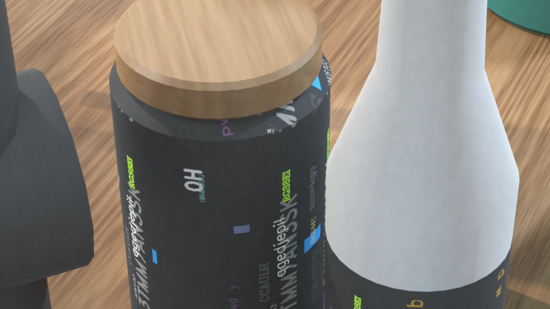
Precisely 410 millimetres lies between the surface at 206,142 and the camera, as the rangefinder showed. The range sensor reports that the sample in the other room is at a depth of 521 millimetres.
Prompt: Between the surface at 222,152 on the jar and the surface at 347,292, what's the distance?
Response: ~57 millimetres.

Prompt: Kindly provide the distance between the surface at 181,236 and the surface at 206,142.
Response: ~40 millimetres.

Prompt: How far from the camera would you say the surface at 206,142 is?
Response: 410 millimetres.

